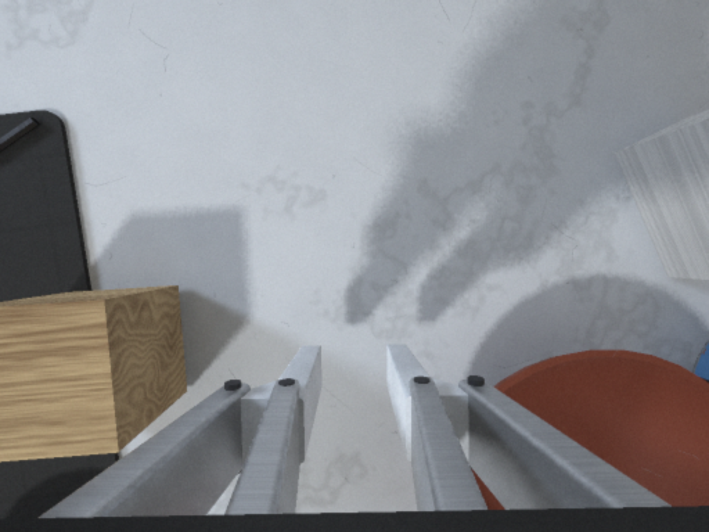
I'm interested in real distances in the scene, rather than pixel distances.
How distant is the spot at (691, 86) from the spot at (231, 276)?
I'd say 0.253 m.
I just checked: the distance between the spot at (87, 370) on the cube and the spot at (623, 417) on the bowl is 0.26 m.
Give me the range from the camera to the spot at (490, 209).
Depth: 0.196 m.
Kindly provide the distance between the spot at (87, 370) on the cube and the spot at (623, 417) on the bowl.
Straight line: 0.26 m.
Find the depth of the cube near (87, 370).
0.131 m.
